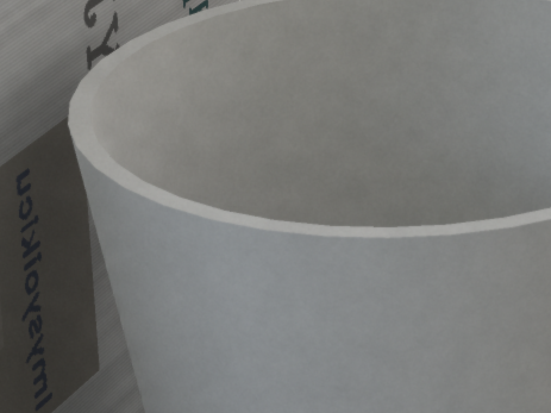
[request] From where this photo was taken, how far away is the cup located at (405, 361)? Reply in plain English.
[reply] Somewhere near 38.6 centimeters.
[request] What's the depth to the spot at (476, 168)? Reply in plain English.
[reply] Close to 45.8 centimeters.
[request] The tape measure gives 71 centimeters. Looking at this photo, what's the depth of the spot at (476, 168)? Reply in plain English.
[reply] The camera is 71 centimeters from the spot at (476, 168).
